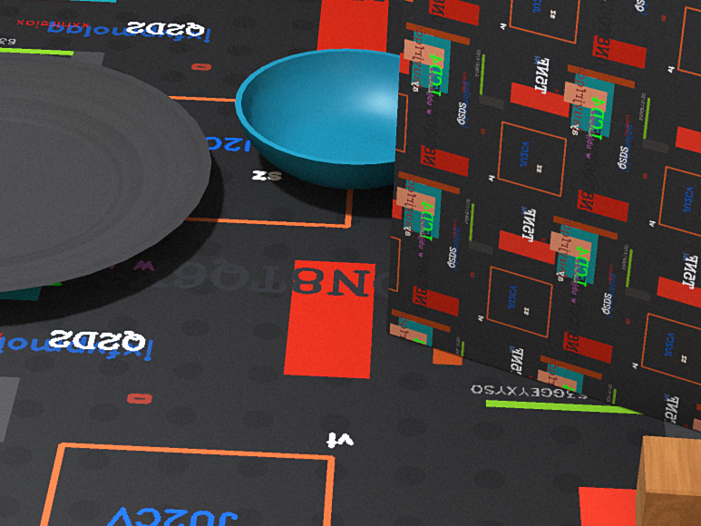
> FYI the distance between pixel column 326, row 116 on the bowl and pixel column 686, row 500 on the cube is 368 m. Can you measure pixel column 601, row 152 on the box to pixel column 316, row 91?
286 millimeters
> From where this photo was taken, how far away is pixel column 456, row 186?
1010 millimeters
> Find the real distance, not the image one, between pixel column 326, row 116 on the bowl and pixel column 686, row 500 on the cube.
I think there's been a mix-up: it looks like 368 millimeters, not 368 m.
